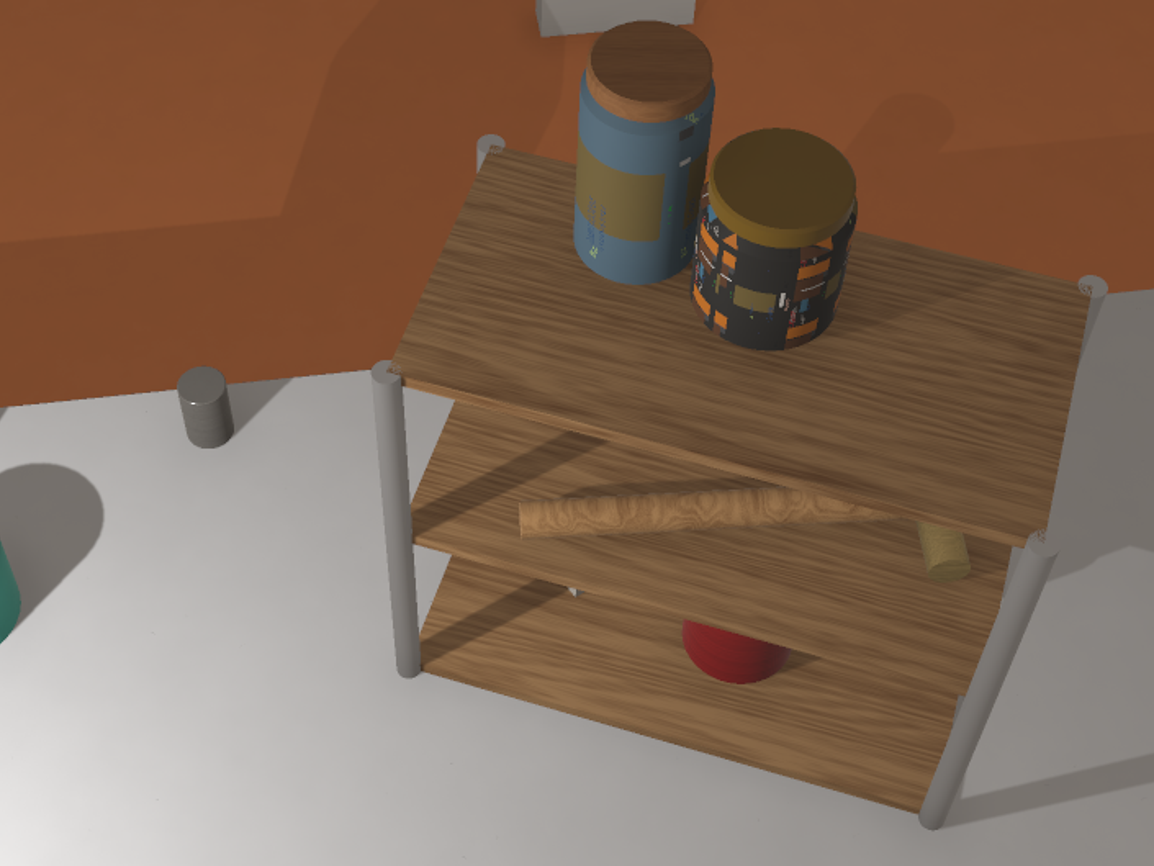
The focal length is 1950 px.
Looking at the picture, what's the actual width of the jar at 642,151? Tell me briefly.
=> The jar at 642,151: about 0.071 metres.
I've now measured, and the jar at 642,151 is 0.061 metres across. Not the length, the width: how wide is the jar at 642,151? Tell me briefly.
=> 0.061 metres wide.
